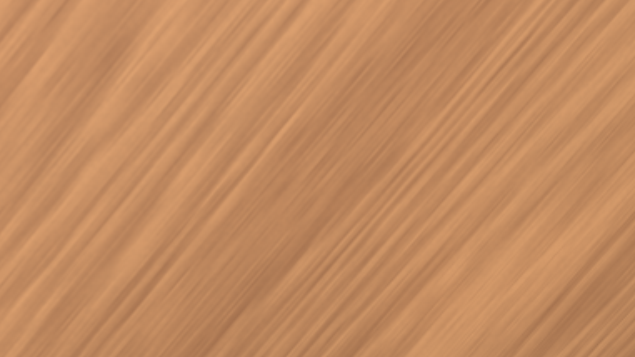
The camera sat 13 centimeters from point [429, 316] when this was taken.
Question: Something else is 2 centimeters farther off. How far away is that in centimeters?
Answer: 15 centimeters

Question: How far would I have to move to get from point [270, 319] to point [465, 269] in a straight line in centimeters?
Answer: 3.3 centimeters

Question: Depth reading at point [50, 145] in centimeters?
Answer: 9.9 centimeters

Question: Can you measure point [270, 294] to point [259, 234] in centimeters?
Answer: 1 centimeter

